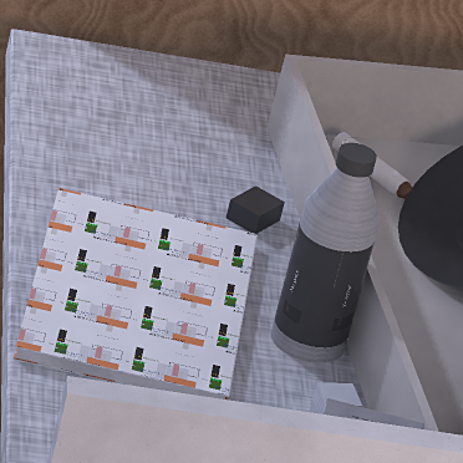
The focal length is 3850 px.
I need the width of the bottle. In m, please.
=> 0.06 meters
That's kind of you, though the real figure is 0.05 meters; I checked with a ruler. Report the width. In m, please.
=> 0.05 meters
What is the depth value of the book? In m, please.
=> 2.57 meters
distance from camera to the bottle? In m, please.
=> 2.53 meters
